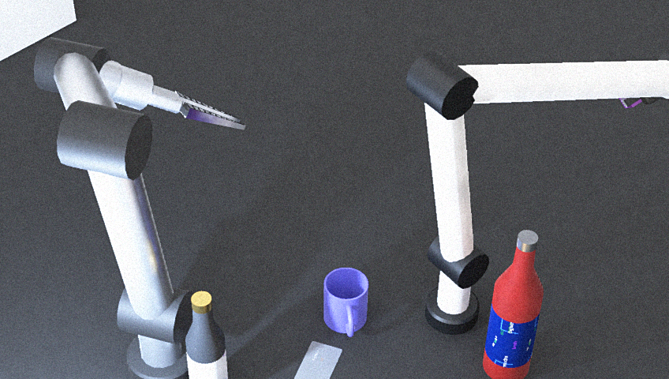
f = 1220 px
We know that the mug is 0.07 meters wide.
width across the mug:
0.07 meters
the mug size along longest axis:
0.11 meters
